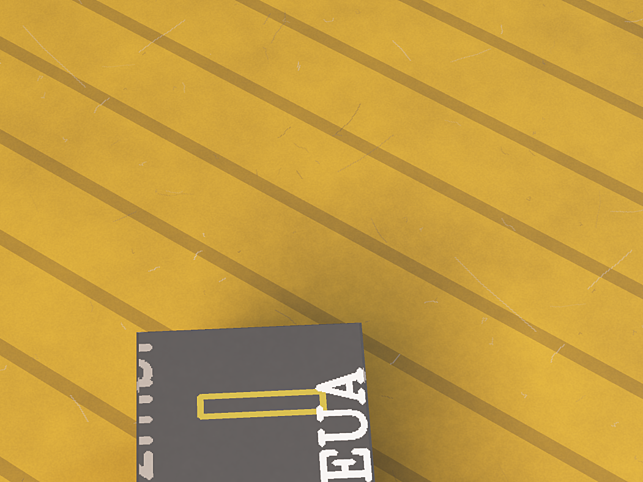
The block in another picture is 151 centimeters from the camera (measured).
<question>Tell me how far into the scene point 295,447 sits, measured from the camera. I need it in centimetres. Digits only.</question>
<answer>55</answer>
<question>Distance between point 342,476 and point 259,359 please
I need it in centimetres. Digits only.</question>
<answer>4</answer>
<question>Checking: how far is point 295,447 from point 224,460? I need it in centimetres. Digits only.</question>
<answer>2</answer>
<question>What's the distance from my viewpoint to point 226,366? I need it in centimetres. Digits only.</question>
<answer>56</answer>
